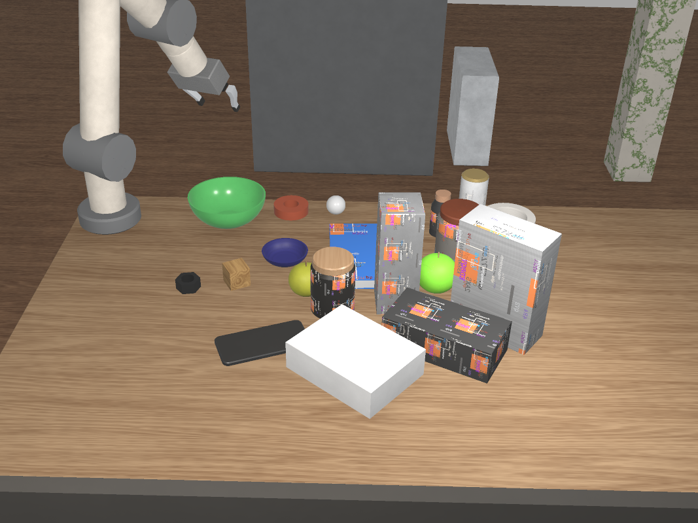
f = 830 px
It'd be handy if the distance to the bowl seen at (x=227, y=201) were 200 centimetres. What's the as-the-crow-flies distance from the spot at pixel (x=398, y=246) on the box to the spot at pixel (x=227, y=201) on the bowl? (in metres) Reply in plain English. Estimated: 0.51 m.
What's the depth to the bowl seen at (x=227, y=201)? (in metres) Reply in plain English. Close to 1.73 m.
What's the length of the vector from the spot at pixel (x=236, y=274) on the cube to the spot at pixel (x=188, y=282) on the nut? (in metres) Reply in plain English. Looks like 0.09 m.
